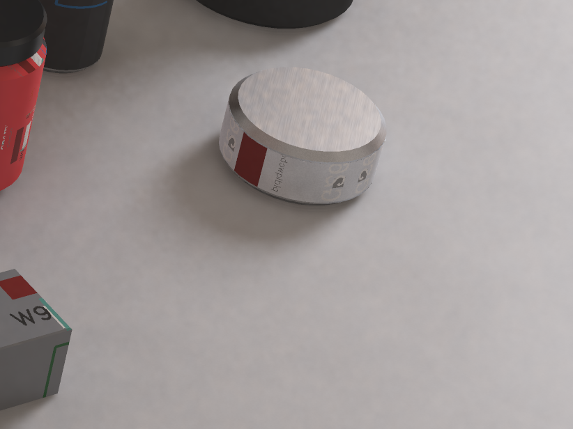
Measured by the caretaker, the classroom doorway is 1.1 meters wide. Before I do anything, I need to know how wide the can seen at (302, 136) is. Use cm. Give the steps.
Depth ≈ 170.5 cm
Edges: (225, 114), (379, 158)
Span in pixels = √((379 - 225)² + (158 - 114)²) = 160 px
Focal length ≈ 3260 px
Actual span = depth × span in pixels / focal length = 170.5 × 160 / 3260 = 8.4 cm
